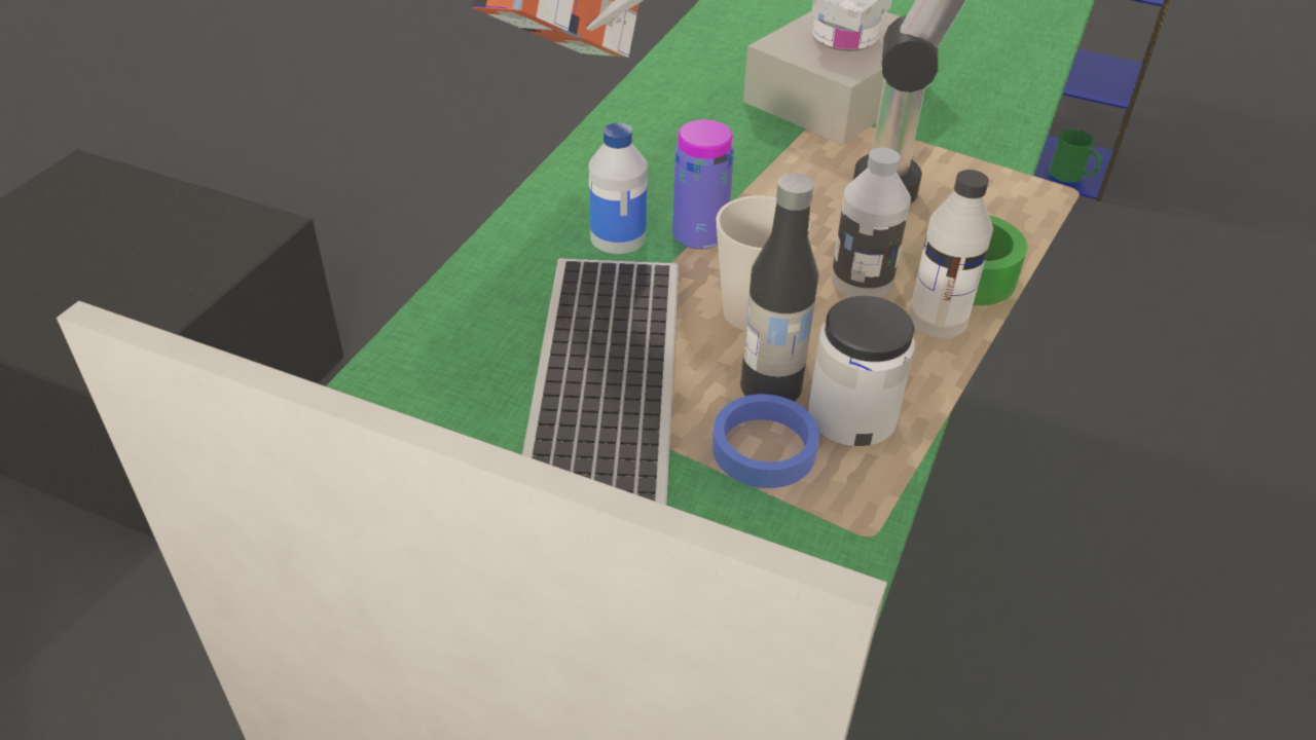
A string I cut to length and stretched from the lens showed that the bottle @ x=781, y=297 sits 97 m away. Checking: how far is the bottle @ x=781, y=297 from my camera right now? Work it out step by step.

97 m can't be right, so I'll go by the picture.
Physical span ~ 5.8 cm
Edge pixels: (750, 281), (817, 290)
Span in the image = sqrt((817 - 750)**2 + (290 - 281)**2) = 68 px
Focal length ~ 1120 px
Depth = focal length * physical span / span in the image = 1120 * 5.8 / 68 = 95.5 cm
